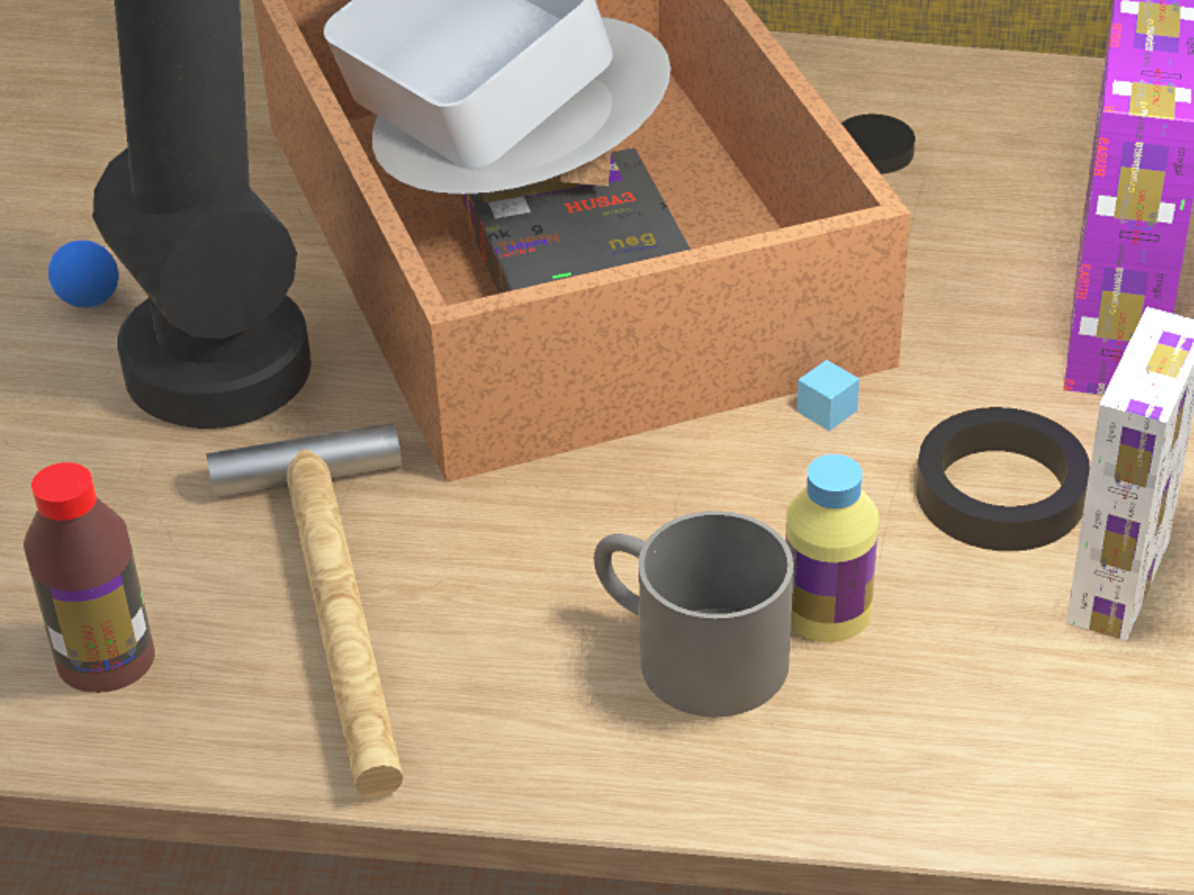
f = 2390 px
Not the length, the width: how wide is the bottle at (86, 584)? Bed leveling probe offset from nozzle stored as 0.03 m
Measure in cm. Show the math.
Depth ≈ 125.2 cm
Edge pixels: (35, 589), (135, 564)
Size in the image = √((135 - 35)² + (589 - 564)²) = 103 px
True size = depth × size in the image / focal length = 125.2 × 103 / 2390 = 5.4 cm
